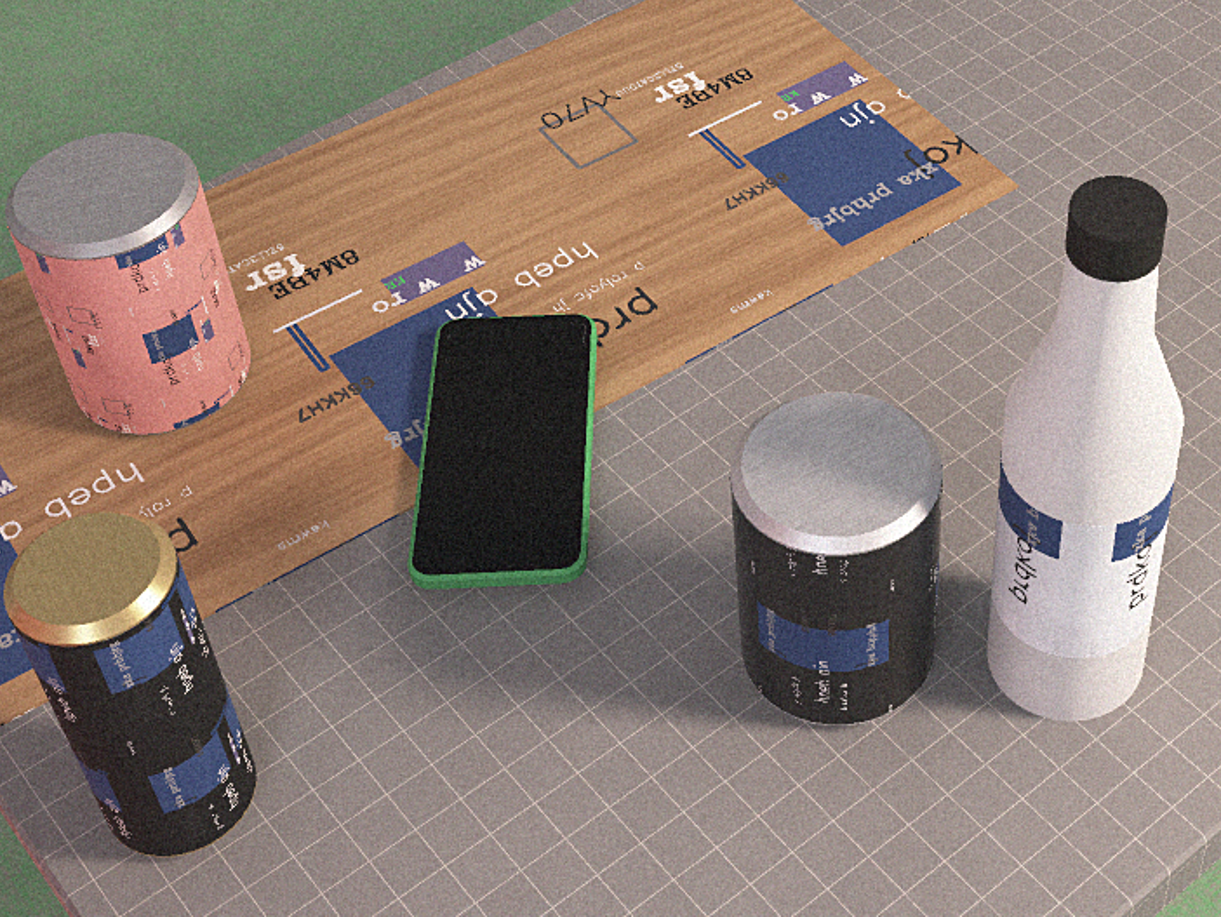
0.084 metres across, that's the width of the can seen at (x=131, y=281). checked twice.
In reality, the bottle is 0.069 metres wide.
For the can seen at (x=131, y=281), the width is 0.084 metres.
